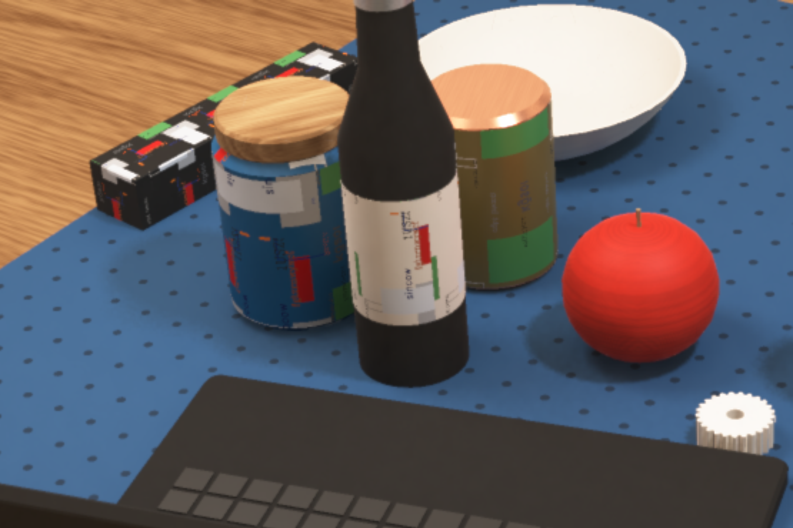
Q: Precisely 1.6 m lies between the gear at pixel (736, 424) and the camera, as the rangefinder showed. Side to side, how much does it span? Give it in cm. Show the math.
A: Distance from the camera = 160.0 cm (given)
Edge pixels: (697, 416), (773, 427)
Size in pixels = sqrt((773 - 697)^2 + (427 - 416)^2) = 77 px
Focal length ≈ 2300 px
Real size = distance from the camera * size in pixels / focal length = 160.0 * 77 / 2300 = 5.4 cm
